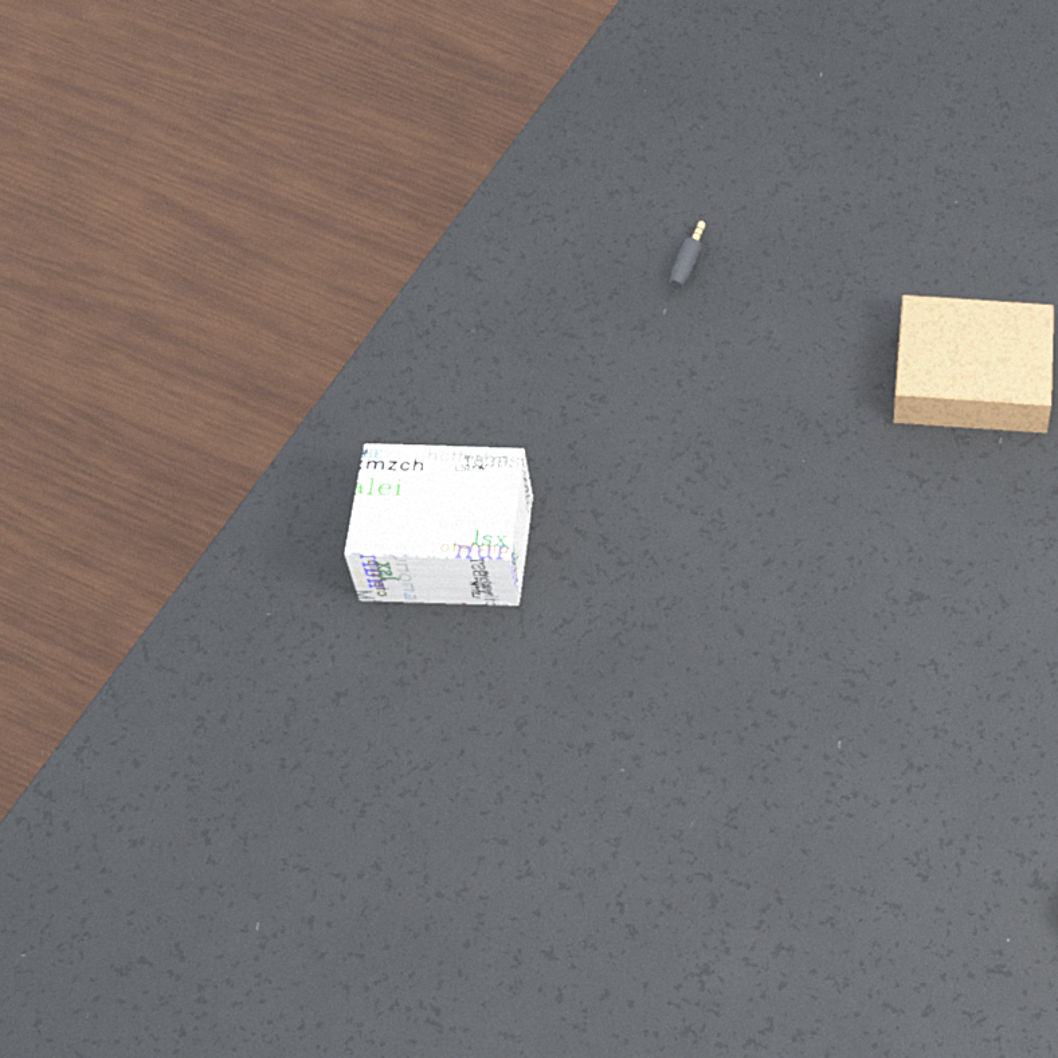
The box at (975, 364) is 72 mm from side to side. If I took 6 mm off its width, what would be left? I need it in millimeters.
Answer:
66
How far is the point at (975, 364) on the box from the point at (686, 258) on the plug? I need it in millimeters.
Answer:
159
